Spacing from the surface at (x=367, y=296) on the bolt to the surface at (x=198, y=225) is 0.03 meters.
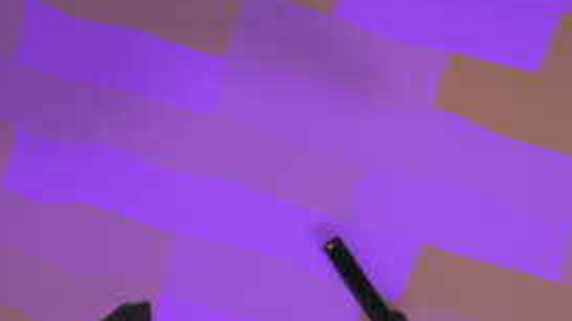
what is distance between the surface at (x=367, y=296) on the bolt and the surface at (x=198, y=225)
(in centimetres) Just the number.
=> 3
